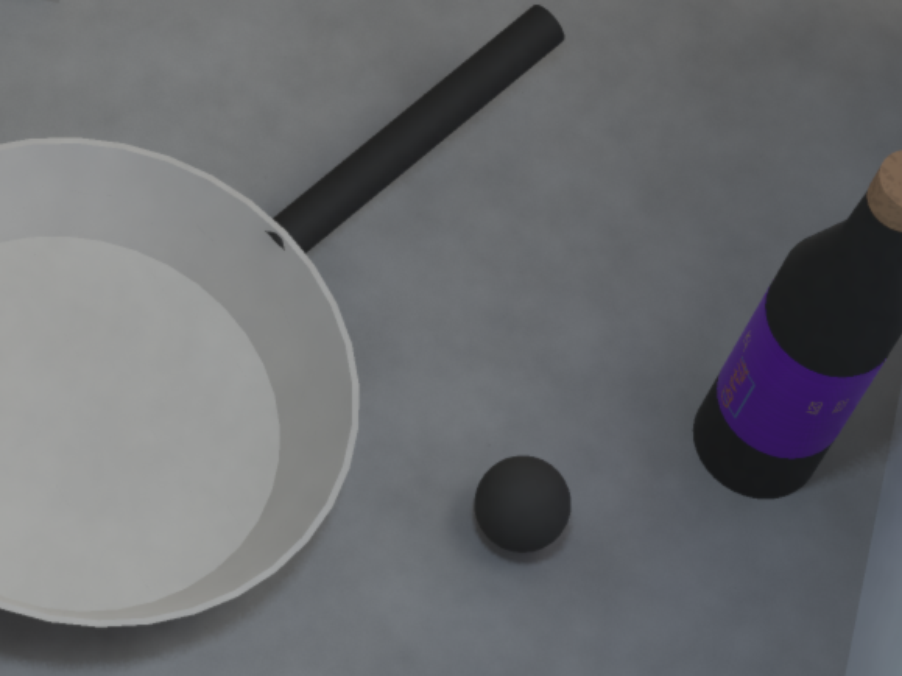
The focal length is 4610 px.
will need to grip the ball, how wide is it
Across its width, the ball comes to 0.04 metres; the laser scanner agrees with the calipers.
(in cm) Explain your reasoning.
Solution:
Real size ~ 4.0 cm, as given
Answer: 4.0 cm
